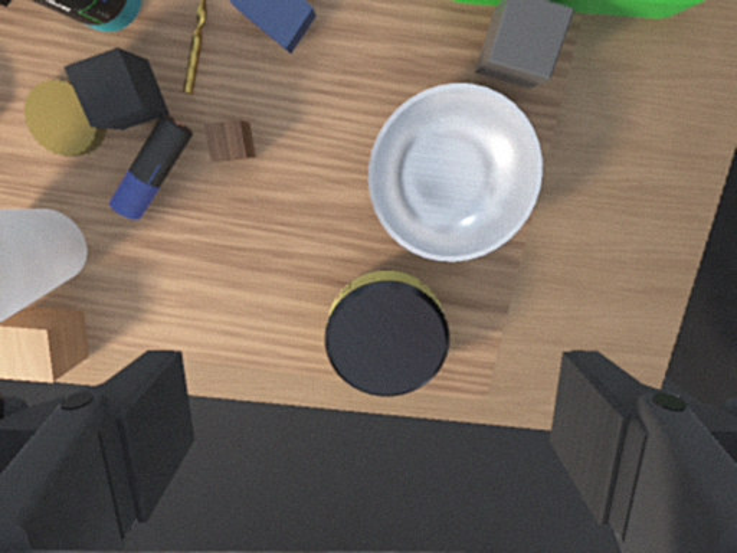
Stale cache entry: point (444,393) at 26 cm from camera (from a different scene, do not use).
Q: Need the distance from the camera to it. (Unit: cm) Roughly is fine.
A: 34 cm.
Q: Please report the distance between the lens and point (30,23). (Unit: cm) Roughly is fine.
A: 28 cm.
